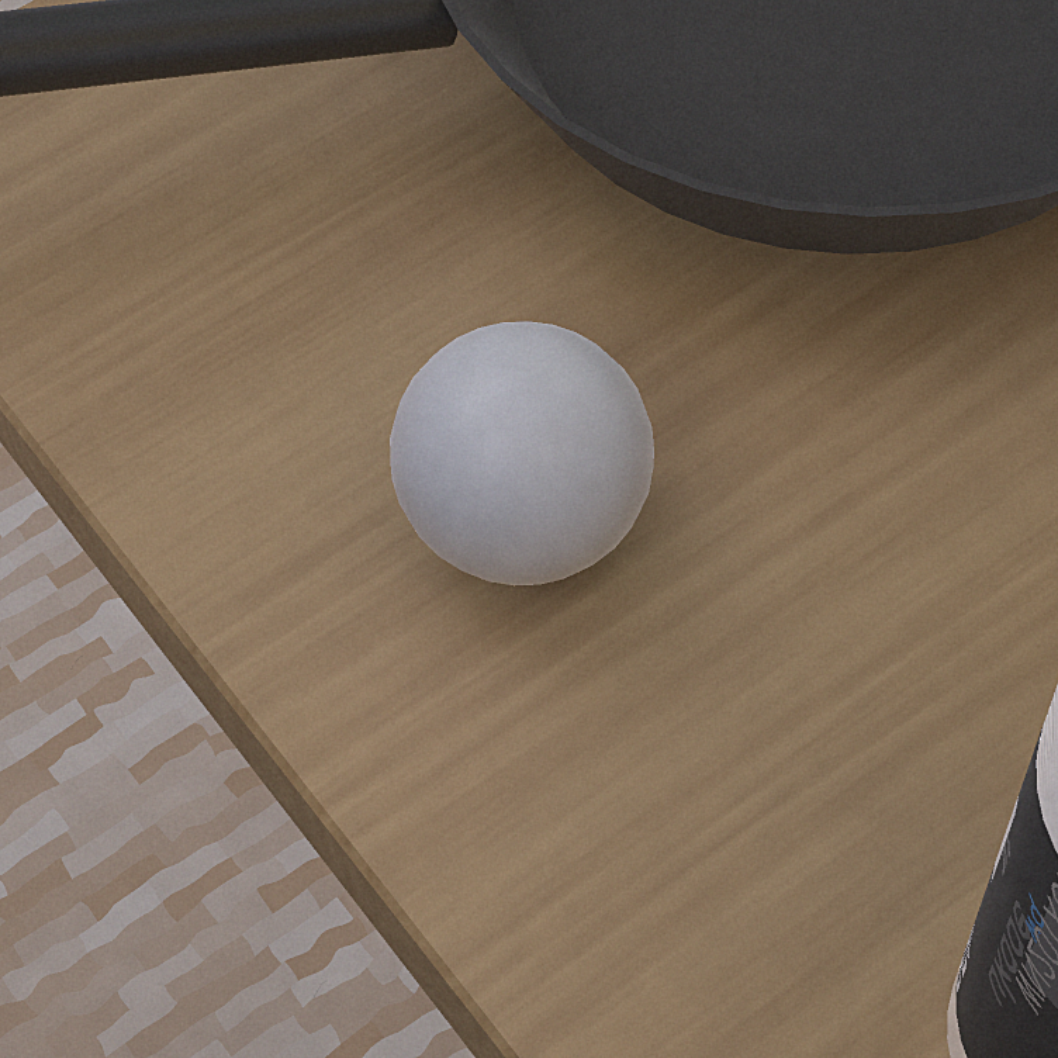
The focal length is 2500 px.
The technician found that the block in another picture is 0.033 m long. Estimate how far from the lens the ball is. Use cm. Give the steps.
True span ≈ 6.1 cm
Opposite edges: (390, 453), (653, 453)
Span in the image = 653 − 390 = 263 px
Depth = focal length × true span / span in the image = 2500 × 6.1 / 263 = 58.0 cm
